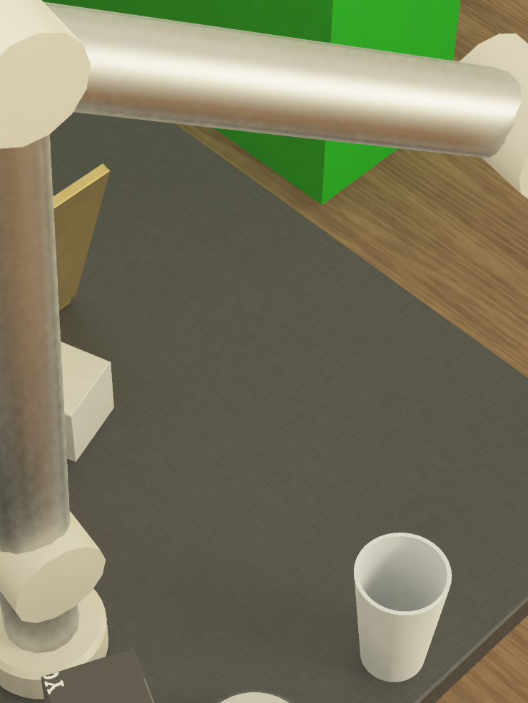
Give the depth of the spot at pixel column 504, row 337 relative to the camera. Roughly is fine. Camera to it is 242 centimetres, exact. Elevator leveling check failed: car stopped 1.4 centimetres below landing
242 centimetres.

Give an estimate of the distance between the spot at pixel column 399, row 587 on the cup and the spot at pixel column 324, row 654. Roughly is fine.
It comes to 8 centimetres.

